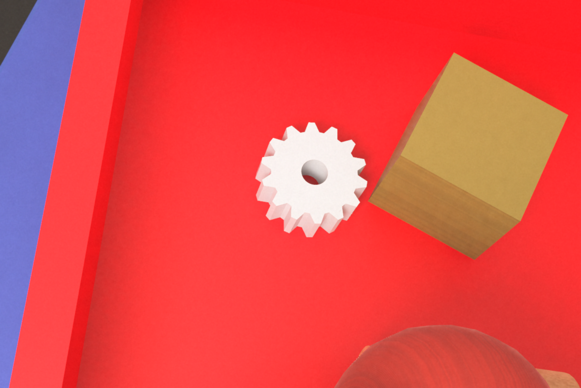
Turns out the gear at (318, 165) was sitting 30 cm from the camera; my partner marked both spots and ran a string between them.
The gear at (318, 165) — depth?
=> 30 cm.
